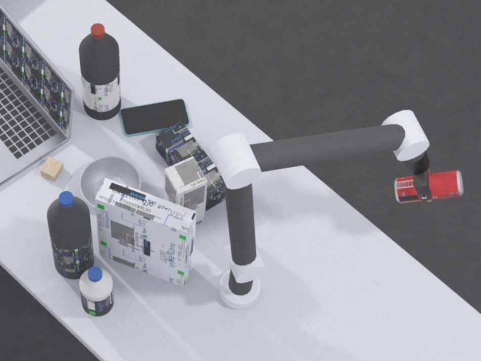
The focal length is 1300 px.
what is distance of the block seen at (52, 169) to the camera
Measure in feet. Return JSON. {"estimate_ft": 9.6}
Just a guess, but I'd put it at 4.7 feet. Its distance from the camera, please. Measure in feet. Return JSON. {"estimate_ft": 9.6}
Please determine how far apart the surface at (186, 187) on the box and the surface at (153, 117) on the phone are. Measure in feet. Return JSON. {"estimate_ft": 1.1}
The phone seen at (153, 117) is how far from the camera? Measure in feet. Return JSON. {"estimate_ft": 9.9}
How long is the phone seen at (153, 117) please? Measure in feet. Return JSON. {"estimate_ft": 0.5}
